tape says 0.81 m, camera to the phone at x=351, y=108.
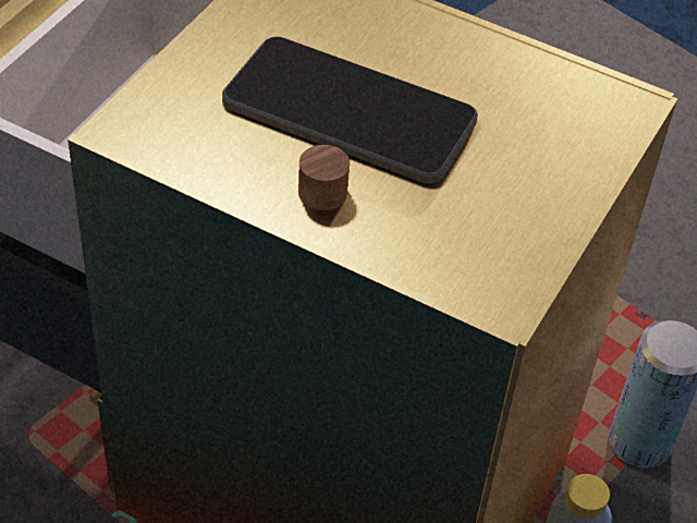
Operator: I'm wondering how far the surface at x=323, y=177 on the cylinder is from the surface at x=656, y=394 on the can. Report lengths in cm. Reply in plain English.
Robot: Straight line: 42.6 cm.
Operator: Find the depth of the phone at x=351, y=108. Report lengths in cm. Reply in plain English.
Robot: That's 81 cm.
